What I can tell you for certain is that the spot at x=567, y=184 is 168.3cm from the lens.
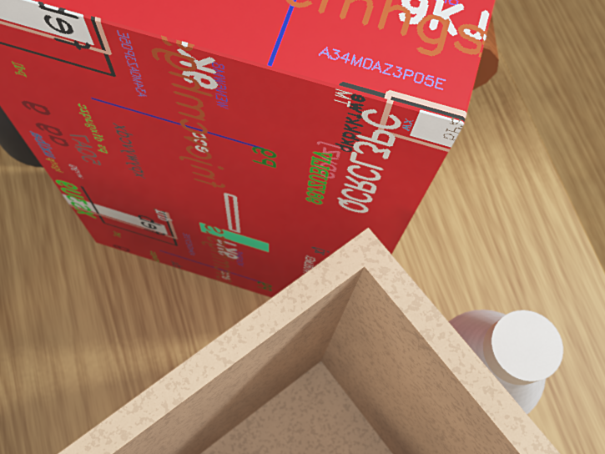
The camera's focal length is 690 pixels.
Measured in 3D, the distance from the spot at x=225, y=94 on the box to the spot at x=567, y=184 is 156.6cm.
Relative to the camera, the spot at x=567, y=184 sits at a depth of 168.3cm.
